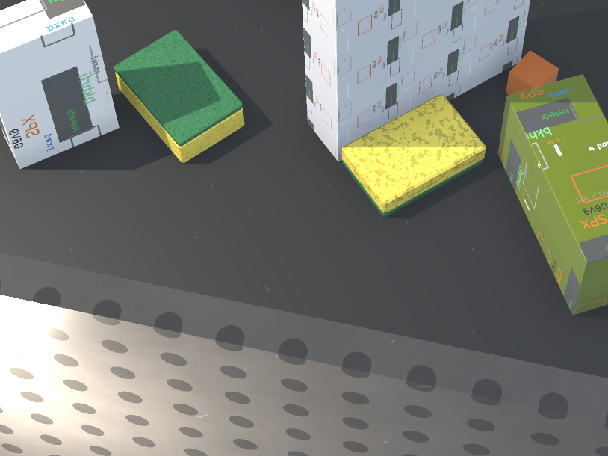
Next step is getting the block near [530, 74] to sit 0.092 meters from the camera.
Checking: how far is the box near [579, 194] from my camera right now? Maybe 1.225 meters.
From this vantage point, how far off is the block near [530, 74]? That's 1.358 meters.
